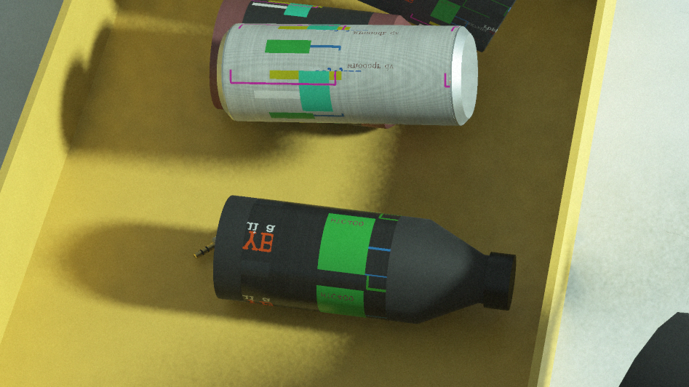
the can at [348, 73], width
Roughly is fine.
5 cm
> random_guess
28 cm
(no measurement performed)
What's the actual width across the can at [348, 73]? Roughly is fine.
5 cm
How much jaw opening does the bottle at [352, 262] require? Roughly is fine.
6 cm
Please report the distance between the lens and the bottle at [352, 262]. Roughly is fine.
115 cm
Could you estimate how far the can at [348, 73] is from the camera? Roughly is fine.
116 cm
